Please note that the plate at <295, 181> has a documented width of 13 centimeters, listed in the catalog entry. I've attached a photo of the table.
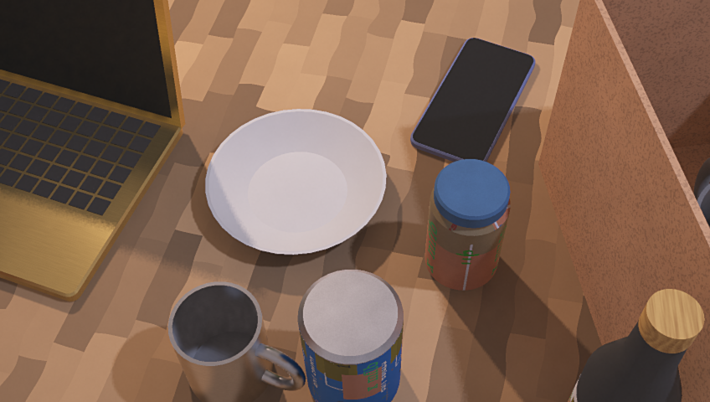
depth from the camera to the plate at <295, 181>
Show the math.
True size = 13.0 cm (from the question)
Edges: (205, 181), (385, 181)
Size in pixels = 385 − 205 = 180 px
Focal length ≈ 860 px
Distance = focal length × true size ÷ size in pixels = 860 × 13.0 ÷ 180 = 62.1 cm
